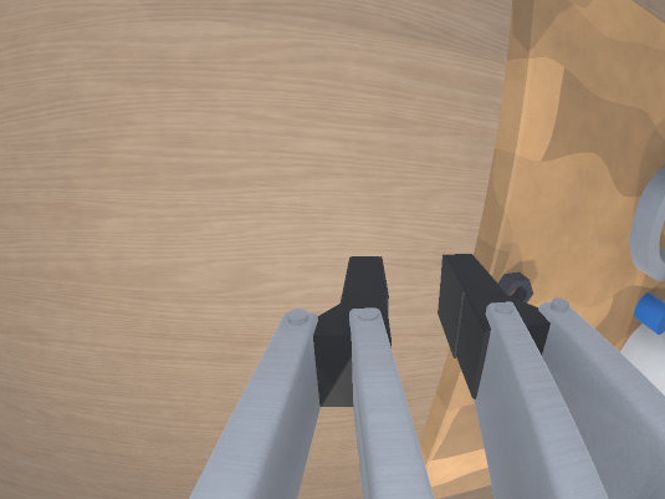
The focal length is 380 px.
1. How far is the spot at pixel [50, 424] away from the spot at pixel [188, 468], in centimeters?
Approx. 56 cm
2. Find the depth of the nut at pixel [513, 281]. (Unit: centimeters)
Approx. 25 cm
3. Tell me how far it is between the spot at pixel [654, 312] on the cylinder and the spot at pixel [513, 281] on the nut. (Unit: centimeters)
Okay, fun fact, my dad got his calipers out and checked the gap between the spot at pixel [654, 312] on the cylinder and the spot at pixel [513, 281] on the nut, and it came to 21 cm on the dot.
21 cm
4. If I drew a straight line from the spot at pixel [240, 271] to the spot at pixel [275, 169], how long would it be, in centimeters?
Approx. 27 cm
